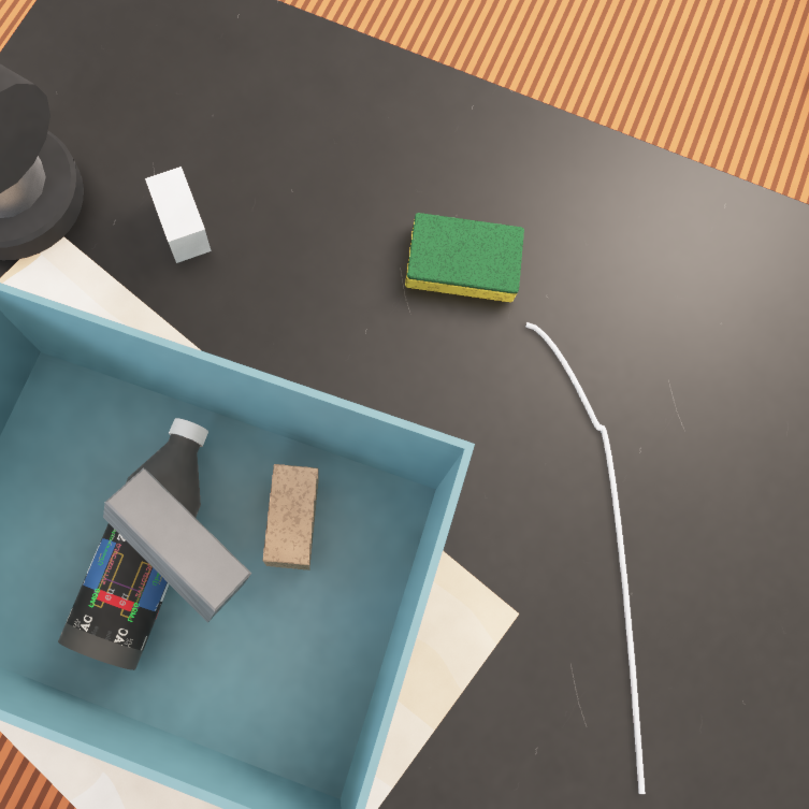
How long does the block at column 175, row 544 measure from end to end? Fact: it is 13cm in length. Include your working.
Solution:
Physical size = 13.0 cm (your figure)
There's nothing to calculate: the length is 13.0 cm.
